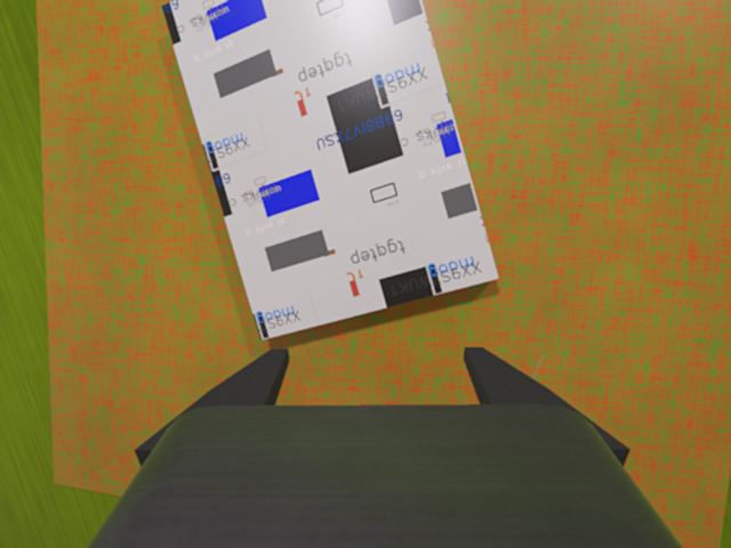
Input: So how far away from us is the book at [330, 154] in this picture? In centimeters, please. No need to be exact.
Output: About 17 centimeters.
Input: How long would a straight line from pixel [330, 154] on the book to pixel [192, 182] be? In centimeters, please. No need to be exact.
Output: About 9 centimeters.
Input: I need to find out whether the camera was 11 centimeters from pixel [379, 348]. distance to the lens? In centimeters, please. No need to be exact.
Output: About 18 centimeters.
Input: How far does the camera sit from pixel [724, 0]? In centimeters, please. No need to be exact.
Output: About 15 centimeters.
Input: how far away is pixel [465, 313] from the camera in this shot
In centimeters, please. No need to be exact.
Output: About 18 centimeters.
